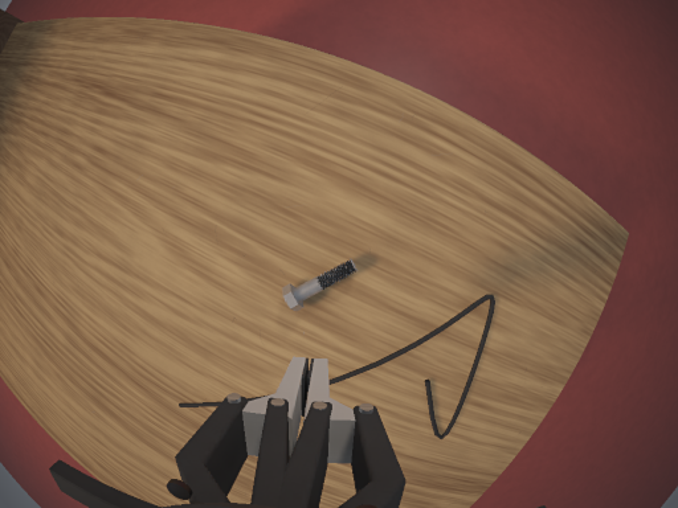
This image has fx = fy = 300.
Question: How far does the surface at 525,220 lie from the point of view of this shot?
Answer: 0.226 meters

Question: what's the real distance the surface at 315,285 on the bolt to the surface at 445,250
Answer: 0.106 meters

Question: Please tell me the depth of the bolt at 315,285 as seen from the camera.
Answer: 0.223 meters

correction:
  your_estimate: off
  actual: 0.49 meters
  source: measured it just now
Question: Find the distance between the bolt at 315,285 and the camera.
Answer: 0.49 meters

